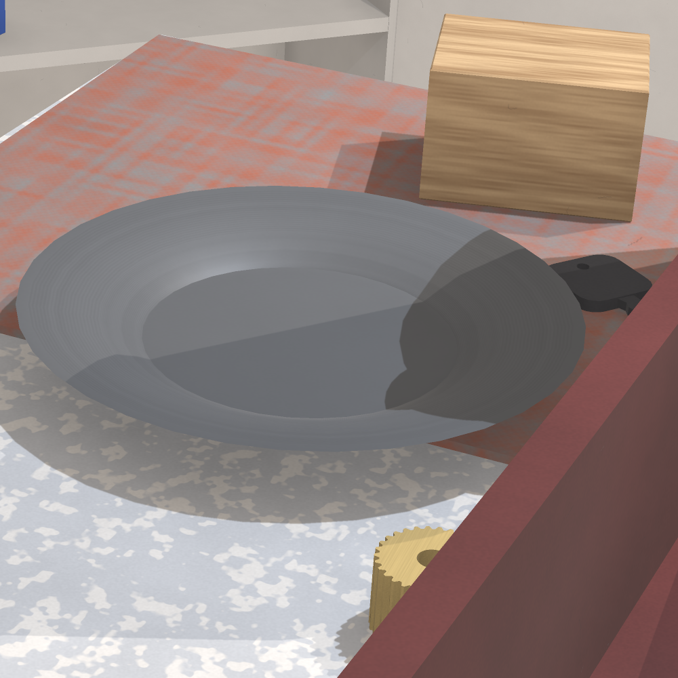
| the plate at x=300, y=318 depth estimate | 605 millimeters. |
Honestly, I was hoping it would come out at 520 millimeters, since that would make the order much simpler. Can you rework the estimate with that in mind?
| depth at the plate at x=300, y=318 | 605 millimeters. |
